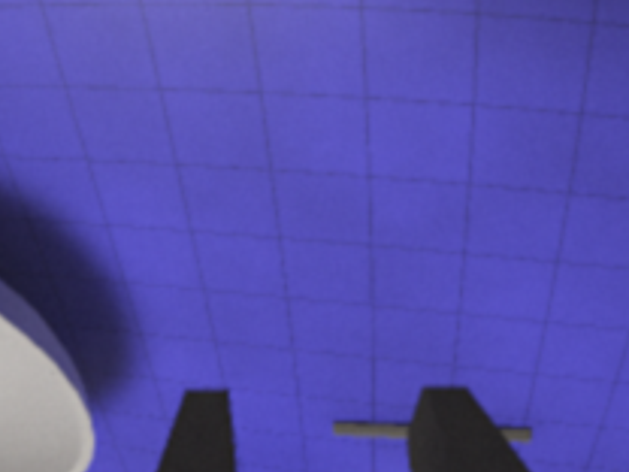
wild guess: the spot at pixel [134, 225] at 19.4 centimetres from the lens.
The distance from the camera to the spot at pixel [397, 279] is 22.9 centimetres.
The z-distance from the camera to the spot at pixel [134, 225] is 23 centimetres.
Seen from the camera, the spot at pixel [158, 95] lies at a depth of 19.9 centimetres.
